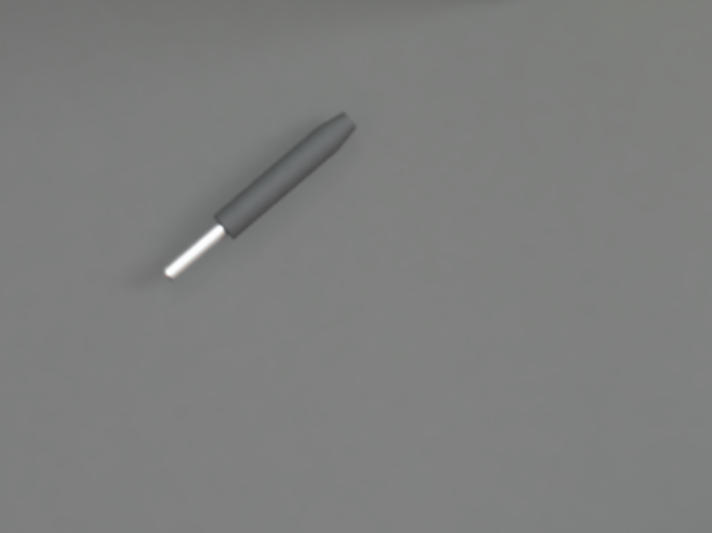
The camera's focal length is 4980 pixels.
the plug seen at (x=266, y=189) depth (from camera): 1190 mm
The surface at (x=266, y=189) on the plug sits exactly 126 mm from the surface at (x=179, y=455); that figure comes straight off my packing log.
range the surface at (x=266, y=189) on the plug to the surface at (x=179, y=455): 126 mm
